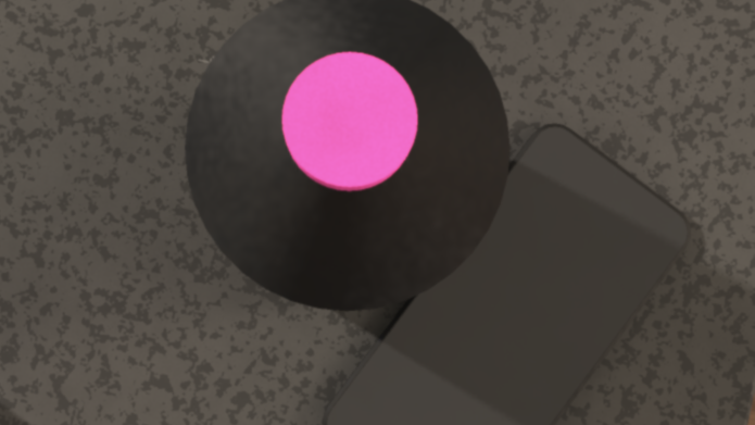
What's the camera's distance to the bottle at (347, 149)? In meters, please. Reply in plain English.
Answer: Relative to the camera, the bottle at (347, 149) sits at a depth of 0.36 m.
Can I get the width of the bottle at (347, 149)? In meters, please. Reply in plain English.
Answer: The true width of the bottle at (347, 149) is 0.086 m.
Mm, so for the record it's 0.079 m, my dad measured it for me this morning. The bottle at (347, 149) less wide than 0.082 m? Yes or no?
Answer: Yes.
